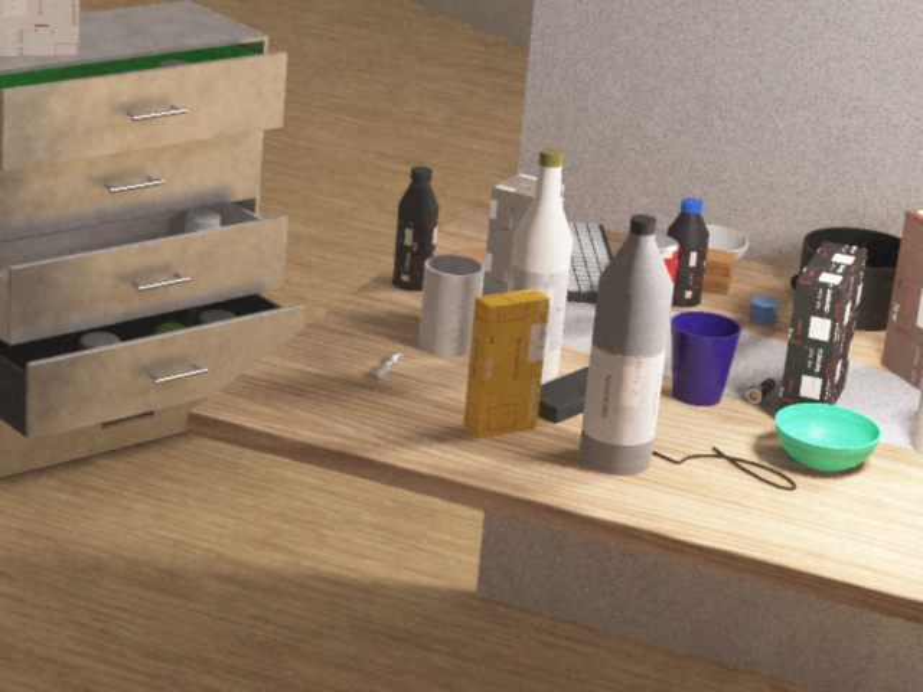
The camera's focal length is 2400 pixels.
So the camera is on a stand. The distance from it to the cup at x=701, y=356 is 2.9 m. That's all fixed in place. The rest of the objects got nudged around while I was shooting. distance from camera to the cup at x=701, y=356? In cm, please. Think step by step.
Depth ≈ 290.0 cm (from the question)
There's nothing to calculate: the depth is 290.0 cm.
